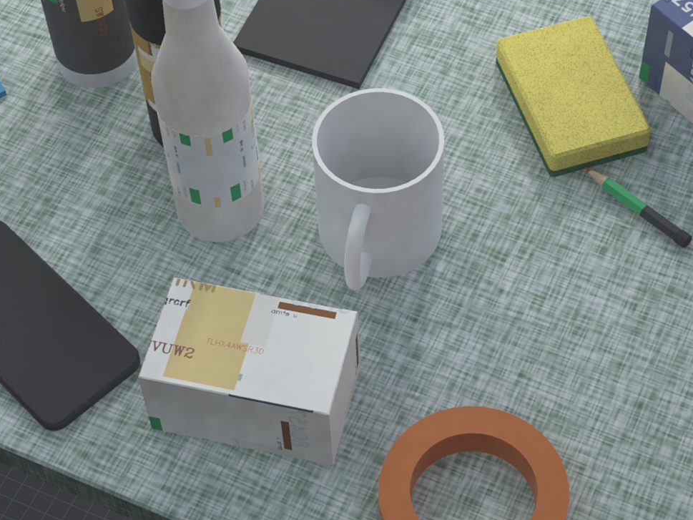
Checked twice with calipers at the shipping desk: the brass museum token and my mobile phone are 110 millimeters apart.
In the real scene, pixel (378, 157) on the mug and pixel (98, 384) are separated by 242 millimeters, point to point.
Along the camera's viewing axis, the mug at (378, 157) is 1140 millimeters out.
